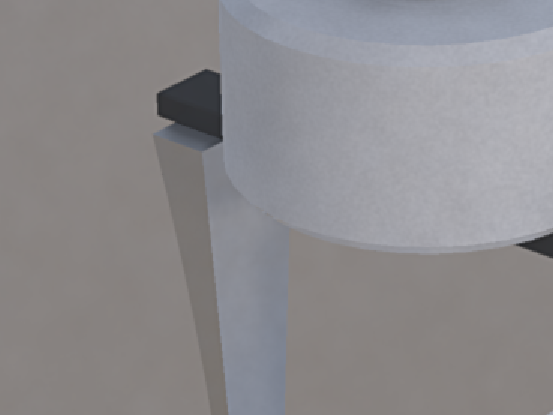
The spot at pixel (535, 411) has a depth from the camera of 344 cm.
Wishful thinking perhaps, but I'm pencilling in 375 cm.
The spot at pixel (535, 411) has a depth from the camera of 344 cm.
